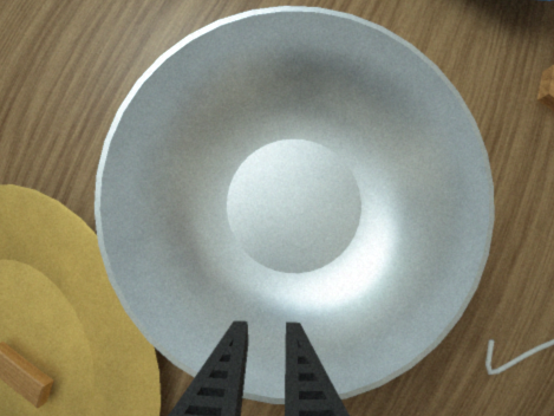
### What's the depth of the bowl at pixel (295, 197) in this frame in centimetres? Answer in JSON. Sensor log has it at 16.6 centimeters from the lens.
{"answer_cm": 16.6}

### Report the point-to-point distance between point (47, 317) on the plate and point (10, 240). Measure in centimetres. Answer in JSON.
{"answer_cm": 4.4}

